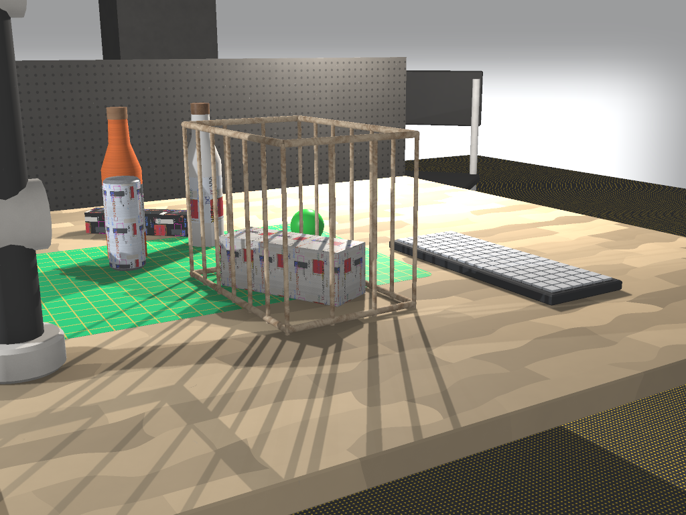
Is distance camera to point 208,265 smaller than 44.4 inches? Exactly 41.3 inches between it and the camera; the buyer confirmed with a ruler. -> Yes
